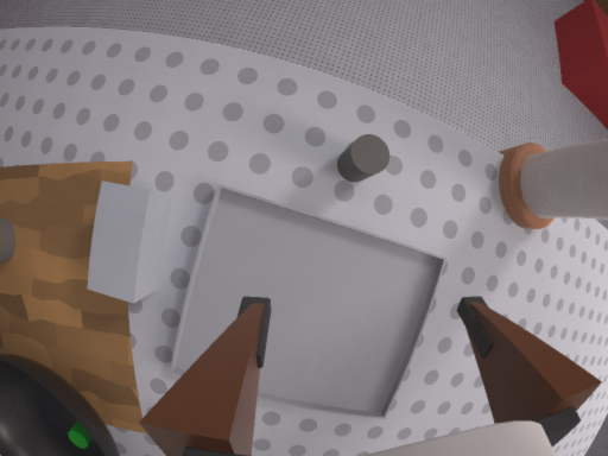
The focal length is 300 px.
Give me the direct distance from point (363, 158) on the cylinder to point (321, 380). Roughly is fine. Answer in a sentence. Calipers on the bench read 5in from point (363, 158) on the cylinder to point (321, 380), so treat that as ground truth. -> A straight line from point (363, 158) on the cylinder to point (321, 380) would be 5in long.
